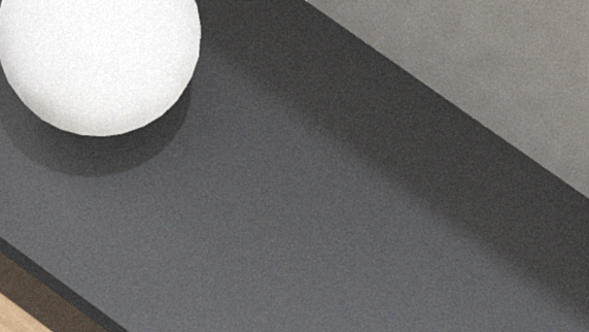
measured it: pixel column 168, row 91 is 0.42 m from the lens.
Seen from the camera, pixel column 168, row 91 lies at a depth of 0.42 m.
